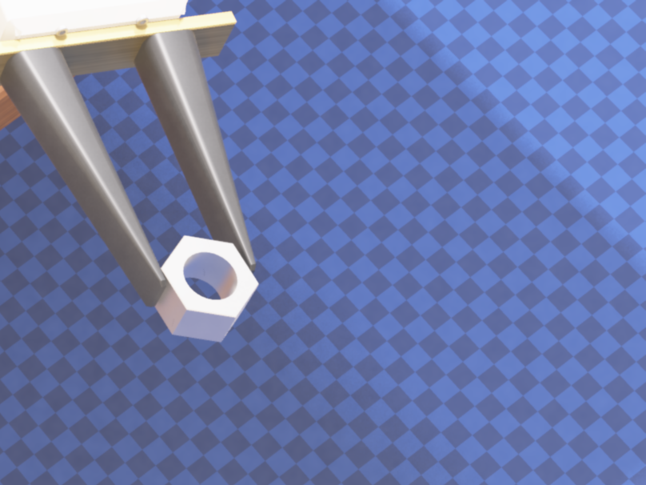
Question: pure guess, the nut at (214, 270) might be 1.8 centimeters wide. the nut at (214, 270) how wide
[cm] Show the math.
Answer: Depth ≈ 95.0 cm
Endpoints: (166, 283), (250, 297)
Span in pixels = √((250 - 166)² + (297 - 283)²) = 85 px
Focal length ≈ 2660 px
Physical span = depth · span in pixels / focal length = 95.0 · 85 / 2660 = 3.0 cm
